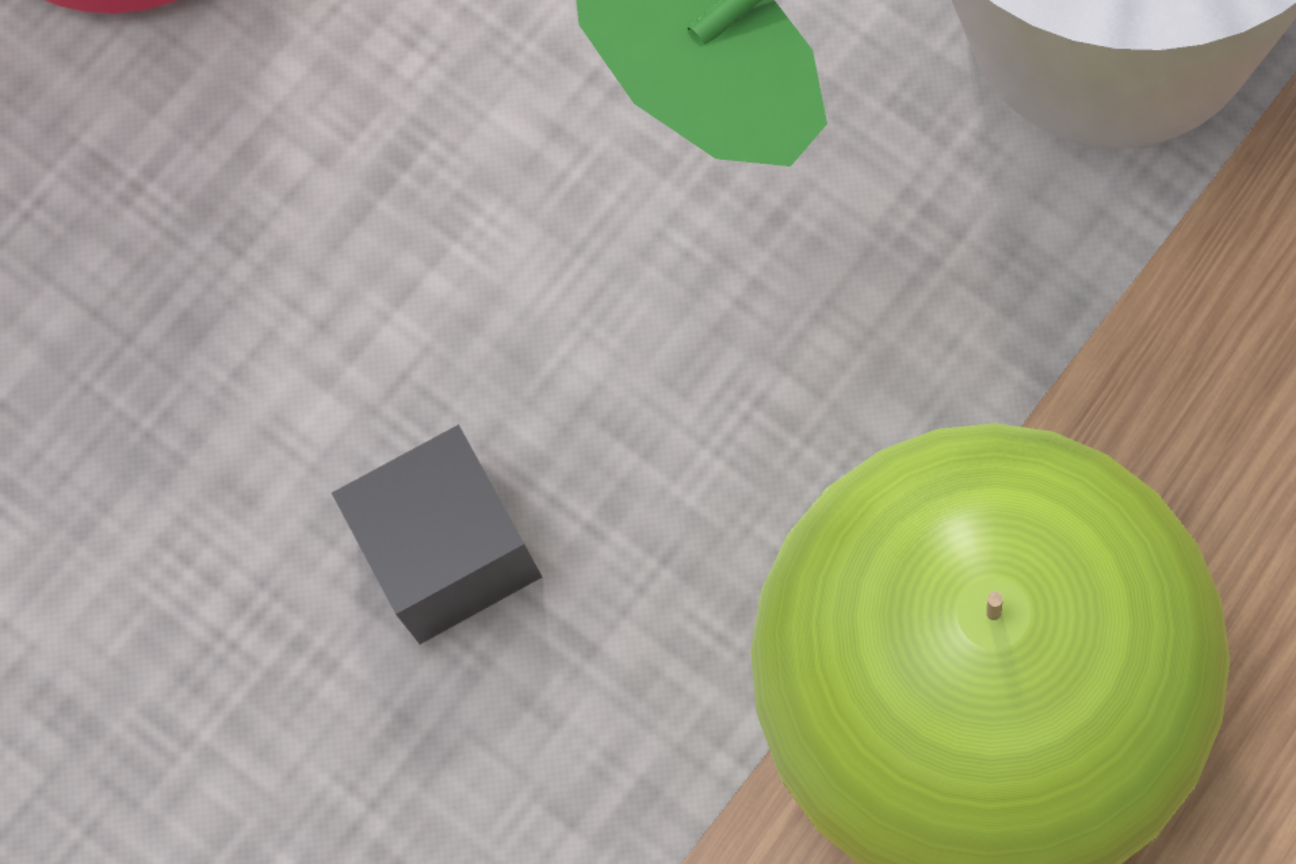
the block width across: 2.6 cm
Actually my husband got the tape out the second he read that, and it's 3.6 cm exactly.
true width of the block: 3.6 cm
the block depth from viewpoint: 73.8 cm
